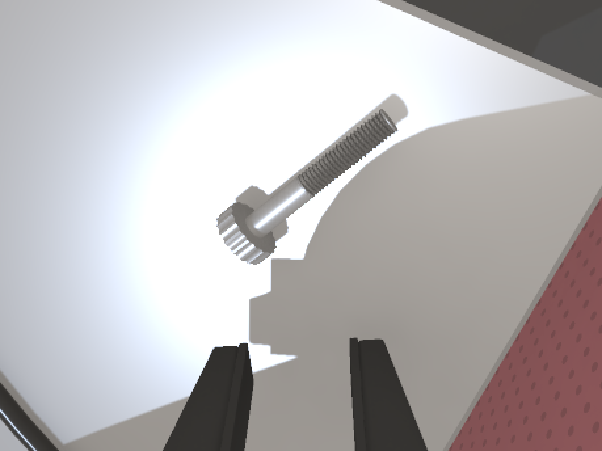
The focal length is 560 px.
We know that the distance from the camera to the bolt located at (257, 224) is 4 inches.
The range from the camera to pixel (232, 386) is 3.8 inches.
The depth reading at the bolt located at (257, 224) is 4 inches.
